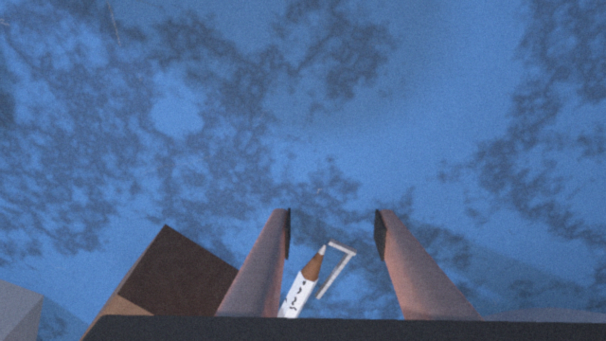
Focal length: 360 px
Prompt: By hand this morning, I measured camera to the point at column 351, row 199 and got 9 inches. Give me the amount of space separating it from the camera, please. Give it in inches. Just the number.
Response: 9

